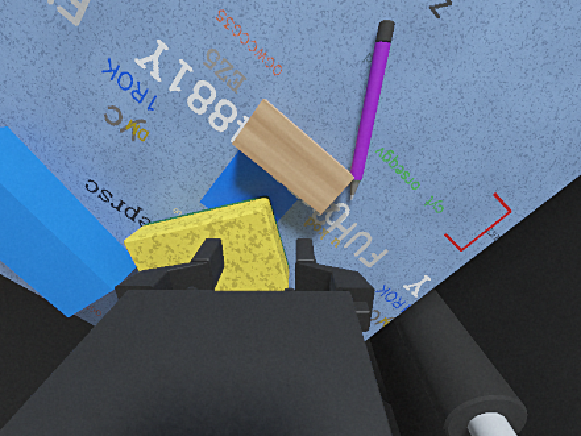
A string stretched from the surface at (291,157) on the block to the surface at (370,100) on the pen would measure 6.6 cm.
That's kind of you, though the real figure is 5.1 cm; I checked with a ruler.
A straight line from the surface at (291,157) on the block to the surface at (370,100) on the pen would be 5.1 cm long.
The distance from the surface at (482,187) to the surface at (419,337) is 19.7 cm.
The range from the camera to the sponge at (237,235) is 15.7 cm.
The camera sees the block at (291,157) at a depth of 15 cm.
